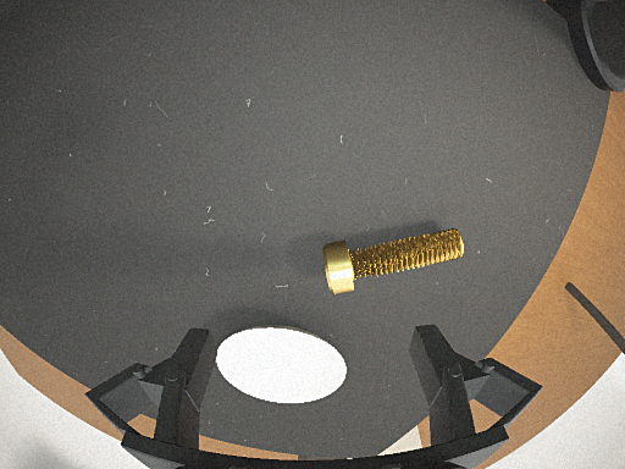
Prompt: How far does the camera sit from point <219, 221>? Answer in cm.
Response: 16.7 centimetres

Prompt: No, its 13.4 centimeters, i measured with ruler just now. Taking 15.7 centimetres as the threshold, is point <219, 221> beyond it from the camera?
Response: no

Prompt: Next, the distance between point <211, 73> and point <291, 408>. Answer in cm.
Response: 26.1 centimetres

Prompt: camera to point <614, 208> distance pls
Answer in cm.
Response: 65.5 centimetres

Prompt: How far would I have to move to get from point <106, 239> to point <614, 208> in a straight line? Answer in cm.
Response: 159.1 centimetres

